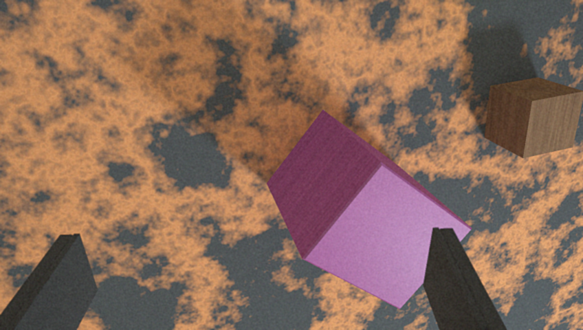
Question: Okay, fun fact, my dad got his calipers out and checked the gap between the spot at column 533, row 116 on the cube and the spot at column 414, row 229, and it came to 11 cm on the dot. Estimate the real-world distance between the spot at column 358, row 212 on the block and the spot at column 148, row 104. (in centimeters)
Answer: 12.2 cm.

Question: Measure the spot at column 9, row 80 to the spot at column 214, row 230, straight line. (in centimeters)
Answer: 13.3 cm.

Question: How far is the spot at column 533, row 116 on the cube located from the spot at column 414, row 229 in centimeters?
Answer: 11 cm.

